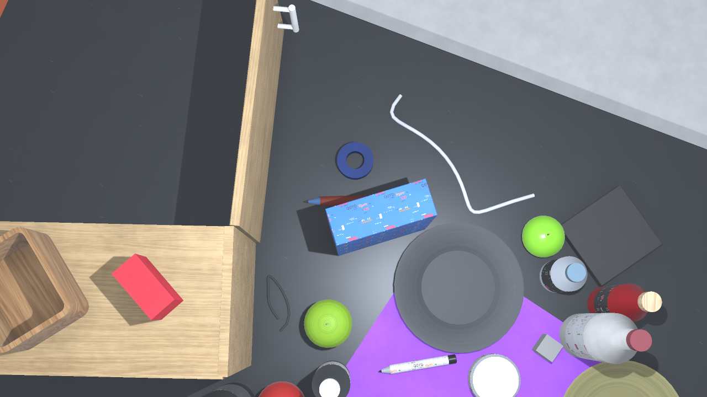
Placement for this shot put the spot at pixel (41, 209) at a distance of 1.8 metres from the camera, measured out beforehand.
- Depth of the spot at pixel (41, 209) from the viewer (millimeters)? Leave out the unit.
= 1800
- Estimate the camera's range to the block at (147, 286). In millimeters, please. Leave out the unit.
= 1361
